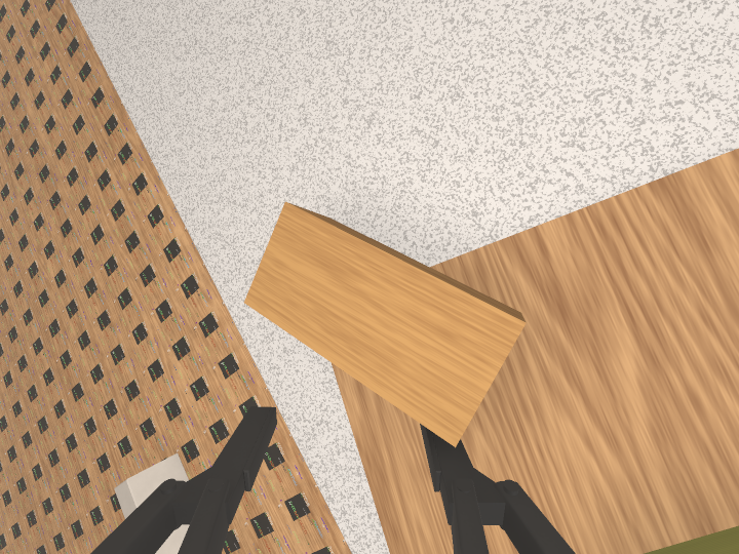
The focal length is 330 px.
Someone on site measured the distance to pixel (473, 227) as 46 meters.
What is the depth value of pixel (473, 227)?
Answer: 46 meters can't be right. It looks like about 0.159 meters.
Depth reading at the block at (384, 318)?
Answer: approximately 0.131 meters
